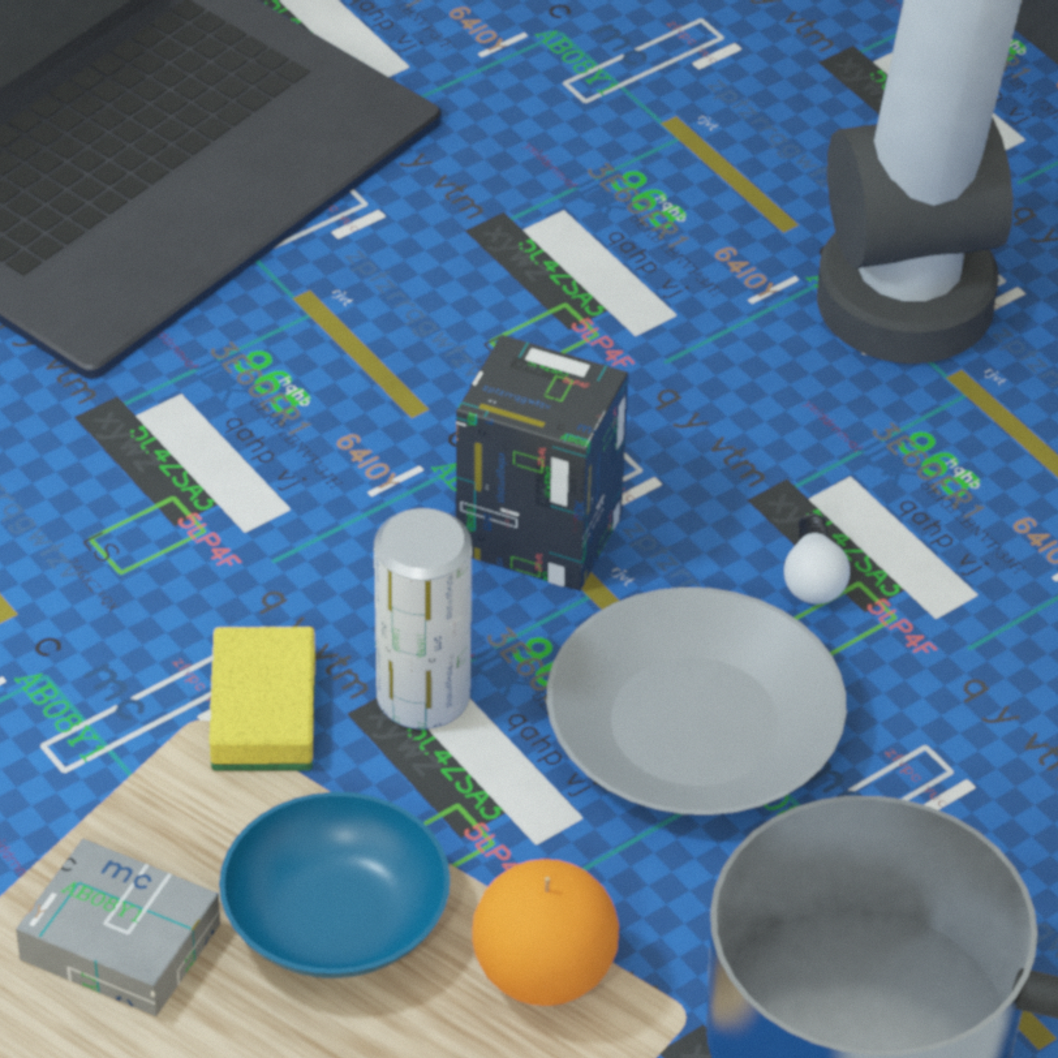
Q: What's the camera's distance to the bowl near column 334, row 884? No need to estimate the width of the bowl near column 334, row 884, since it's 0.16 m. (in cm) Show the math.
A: Real size = 16.0 cm (from the question)
Edge pixels: (219, 885), (448, 885)
Size in the image = 448 − 219 = 229 px
Focal length ≈ 4000 px
Depth = focal length × real size ÷ size in the image = 4000 × 16.0 ÷ 229 = 279.5 cm
